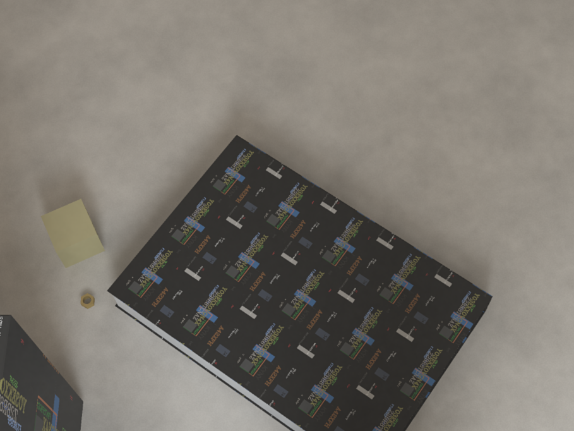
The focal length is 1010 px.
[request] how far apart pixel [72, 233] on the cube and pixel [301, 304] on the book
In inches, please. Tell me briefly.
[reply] Close to 7.1 in.
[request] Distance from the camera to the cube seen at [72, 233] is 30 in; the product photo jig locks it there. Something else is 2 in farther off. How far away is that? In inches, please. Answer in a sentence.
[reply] That comes to 32 in.
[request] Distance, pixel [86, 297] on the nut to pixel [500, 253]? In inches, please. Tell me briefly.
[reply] 12.6 in
